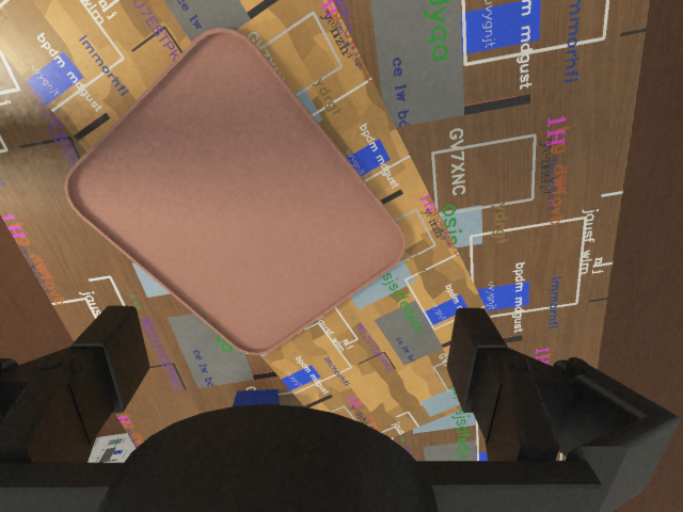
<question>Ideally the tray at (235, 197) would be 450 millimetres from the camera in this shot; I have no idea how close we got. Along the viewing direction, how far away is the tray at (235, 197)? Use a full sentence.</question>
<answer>In camera coordinates, the tray at (235, 197) has a depth of 405 millimetres.</answer>
